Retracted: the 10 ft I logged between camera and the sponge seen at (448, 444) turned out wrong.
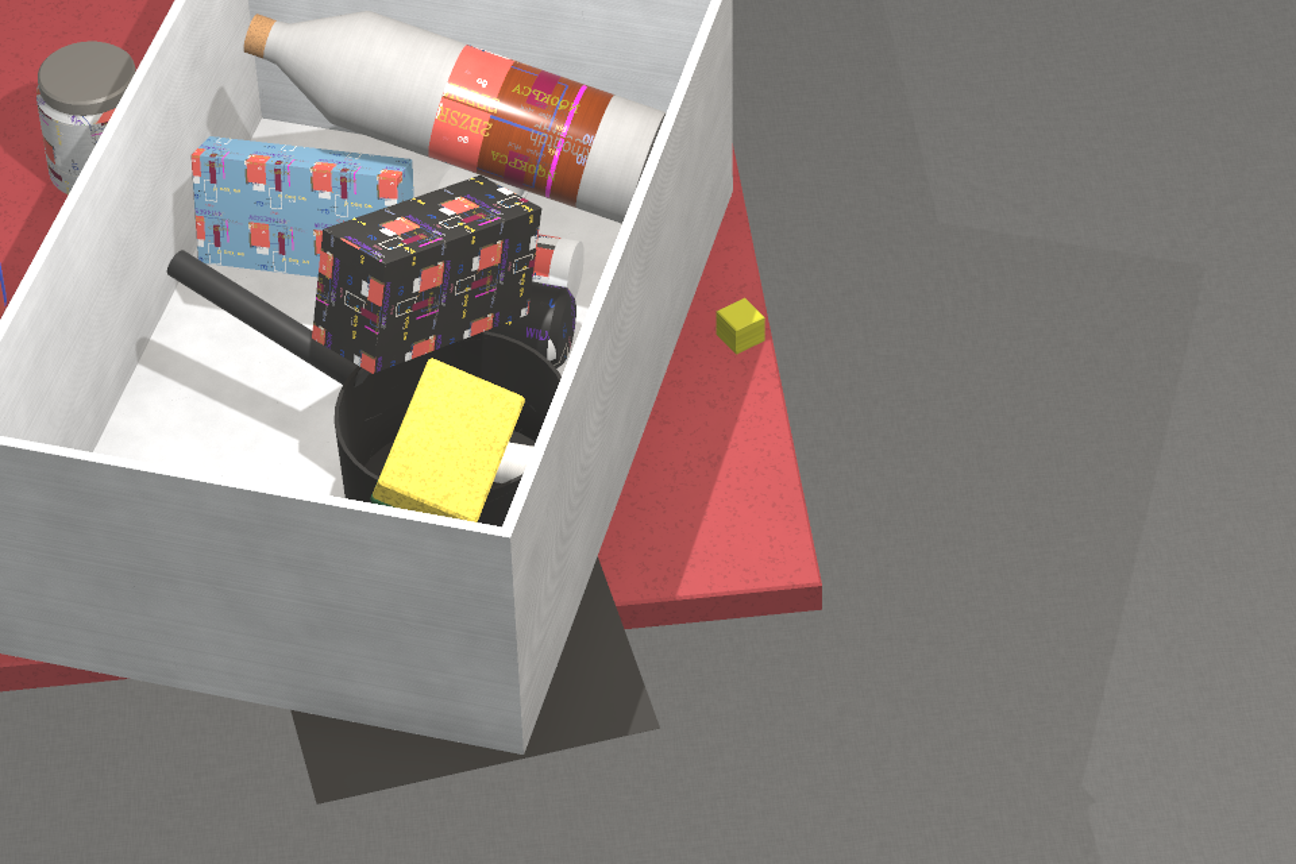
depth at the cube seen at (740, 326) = 10 ft.
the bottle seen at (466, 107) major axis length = 1 ft.
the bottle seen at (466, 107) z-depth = 9 ft.
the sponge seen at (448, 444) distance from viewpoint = 9 ft.
